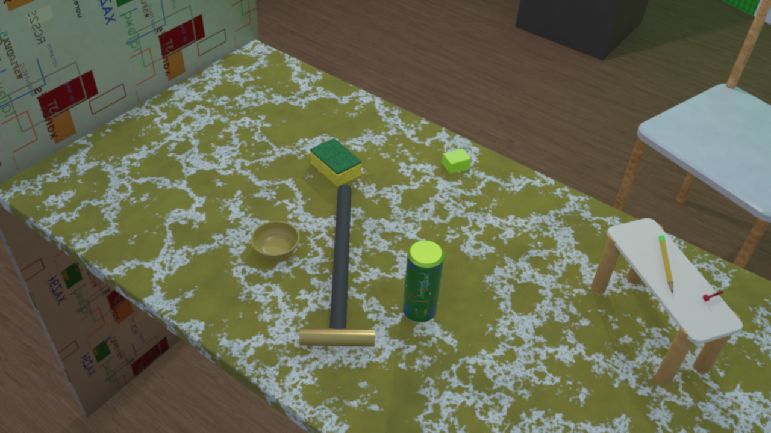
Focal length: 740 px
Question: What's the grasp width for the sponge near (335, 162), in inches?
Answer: 2.5 inches

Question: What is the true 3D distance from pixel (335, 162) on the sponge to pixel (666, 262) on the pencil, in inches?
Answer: 23.3 inches

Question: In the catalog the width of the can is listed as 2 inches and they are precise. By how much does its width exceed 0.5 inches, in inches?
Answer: 1.5 inches

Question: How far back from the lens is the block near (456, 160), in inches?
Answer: 54.3 inches

